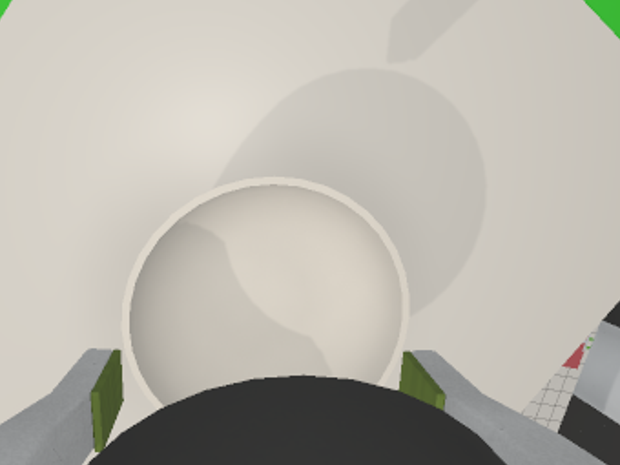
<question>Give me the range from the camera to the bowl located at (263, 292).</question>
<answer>7.9 in.</answer>
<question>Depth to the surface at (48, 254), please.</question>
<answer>6.9 in.</answer>
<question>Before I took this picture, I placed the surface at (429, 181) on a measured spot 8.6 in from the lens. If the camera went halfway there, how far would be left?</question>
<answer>4.3 in.</answer>
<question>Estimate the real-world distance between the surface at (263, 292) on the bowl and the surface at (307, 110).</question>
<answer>3.4 in.</answer>
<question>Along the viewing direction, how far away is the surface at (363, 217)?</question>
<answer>7 in.</answer>
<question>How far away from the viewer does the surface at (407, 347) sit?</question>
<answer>9.2 in.</answer>
